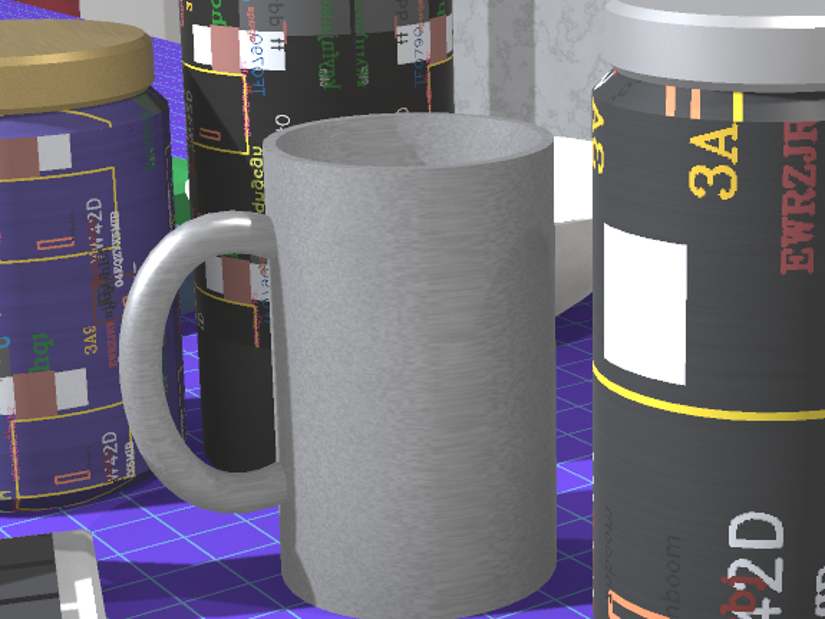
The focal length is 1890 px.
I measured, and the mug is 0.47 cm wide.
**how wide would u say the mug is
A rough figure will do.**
About 10 cm, going by the photo. Is 0.47 cm a typo?

